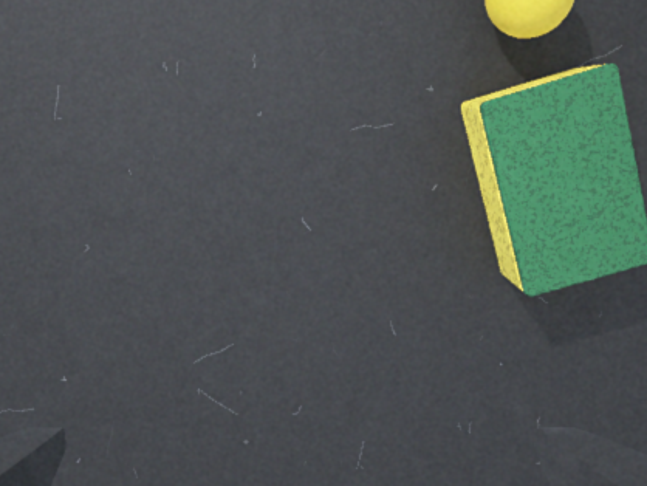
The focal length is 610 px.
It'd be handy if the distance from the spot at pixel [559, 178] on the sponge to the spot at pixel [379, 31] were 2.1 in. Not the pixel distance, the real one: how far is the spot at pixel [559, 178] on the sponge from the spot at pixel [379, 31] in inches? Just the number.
4.5
